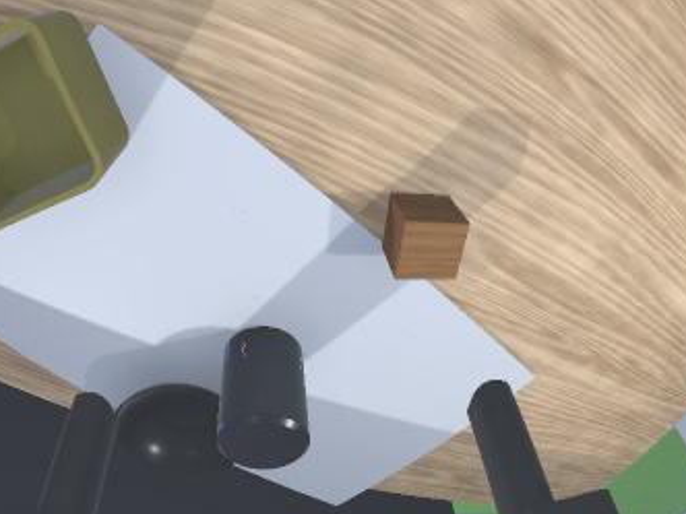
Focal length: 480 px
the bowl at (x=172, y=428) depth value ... 483 millimeters
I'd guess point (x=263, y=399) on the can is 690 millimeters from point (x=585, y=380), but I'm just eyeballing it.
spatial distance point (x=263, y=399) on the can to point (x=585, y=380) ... 429 millimeters
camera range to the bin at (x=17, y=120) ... 289 millimeters
